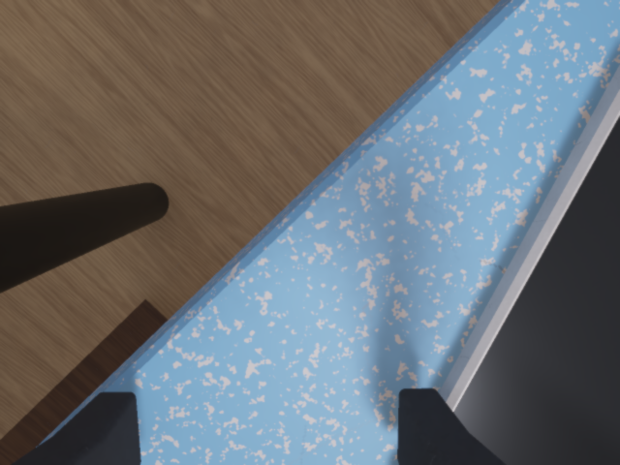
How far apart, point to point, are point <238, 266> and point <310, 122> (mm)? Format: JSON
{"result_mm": 954}

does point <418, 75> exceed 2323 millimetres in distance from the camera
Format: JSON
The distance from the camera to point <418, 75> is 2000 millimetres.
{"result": false}

